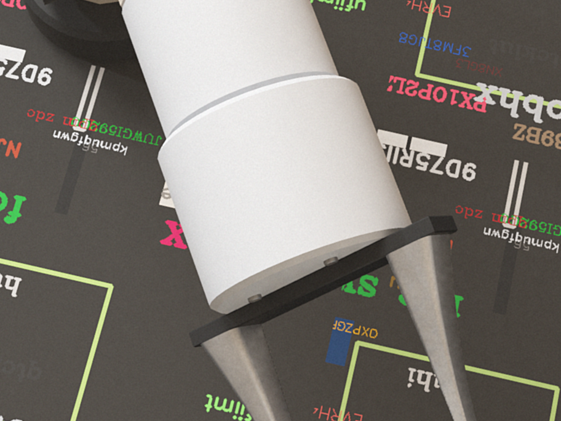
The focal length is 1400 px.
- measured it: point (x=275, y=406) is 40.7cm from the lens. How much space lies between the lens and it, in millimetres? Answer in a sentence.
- Relative to the camera, point (x=275, y=406) sits at a depth of 407 mm.
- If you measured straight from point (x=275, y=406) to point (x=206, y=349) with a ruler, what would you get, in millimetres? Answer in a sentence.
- Measured in 3D, the distance from point (x=275, y=406) to point (x=206, y=349) is 26 mm.
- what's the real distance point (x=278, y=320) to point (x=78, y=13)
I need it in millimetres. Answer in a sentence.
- The segment joining point (x=278, y=320) and point (x=78, y=13) has a length of 179 mm.
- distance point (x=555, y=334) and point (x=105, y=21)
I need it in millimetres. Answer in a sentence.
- In the real scene, point (x=555, y=334) and point (x=105, y=21) are separated by 265 mm, point to point.
